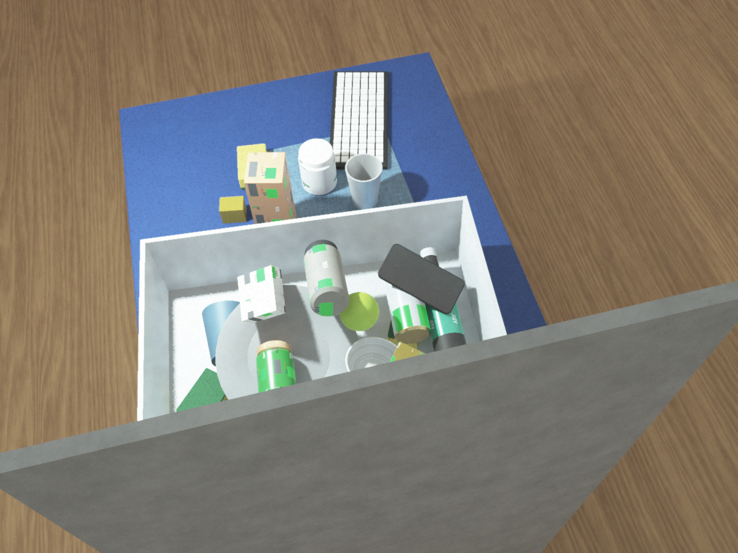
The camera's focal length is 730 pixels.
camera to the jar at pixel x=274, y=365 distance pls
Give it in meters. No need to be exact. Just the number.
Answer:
1.2
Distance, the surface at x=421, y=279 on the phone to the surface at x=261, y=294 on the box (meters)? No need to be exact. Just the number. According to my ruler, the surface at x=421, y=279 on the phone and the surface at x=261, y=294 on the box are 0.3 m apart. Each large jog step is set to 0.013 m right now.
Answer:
0.3
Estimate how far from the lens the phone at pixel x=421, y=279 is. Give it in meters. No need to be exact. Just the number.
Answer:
1.4
